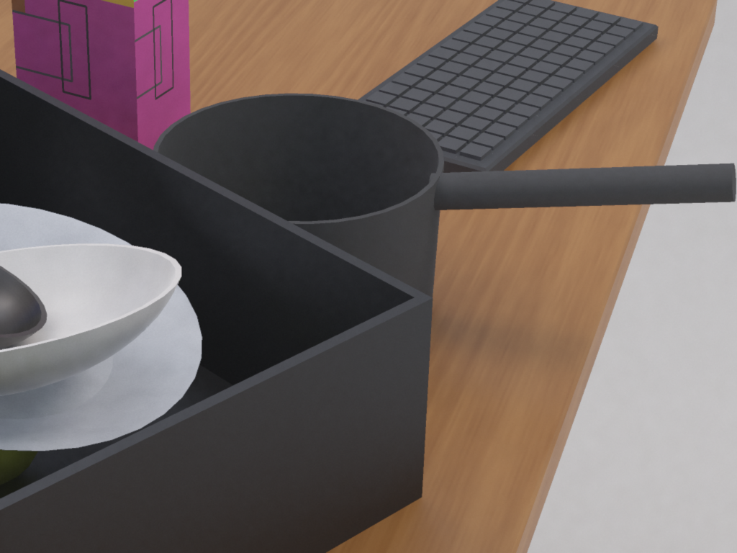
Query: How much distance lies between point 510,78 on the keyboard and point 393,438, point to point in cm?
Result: 52
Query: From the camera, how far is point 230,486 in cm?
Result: 90
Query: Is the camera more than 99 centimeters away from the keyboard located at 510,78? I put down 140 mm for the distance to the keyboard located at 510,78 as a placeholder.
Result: yes
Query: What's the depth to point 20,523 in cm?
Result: 81.1
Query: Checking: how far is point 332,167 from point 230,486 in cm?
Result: 37.6
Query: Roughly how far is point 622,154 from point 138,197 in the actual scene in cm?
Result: 41.1
